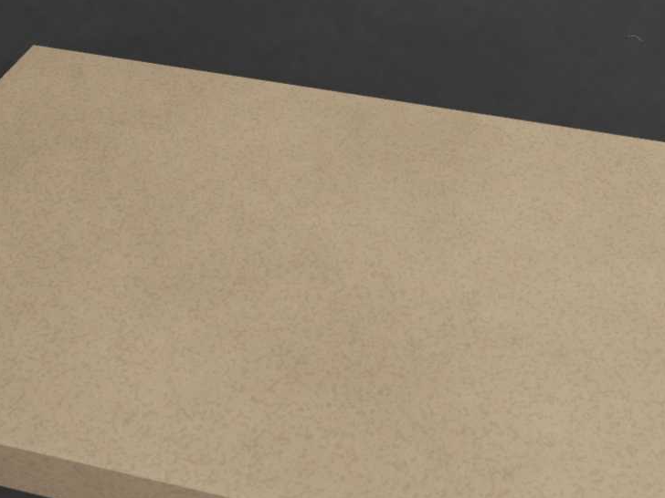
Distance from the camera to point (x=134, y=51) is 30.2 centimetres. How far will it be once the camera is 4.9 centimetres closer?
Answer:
25.3 centimetres
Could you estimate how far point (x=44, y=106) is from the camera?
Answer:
24.1 centimetres
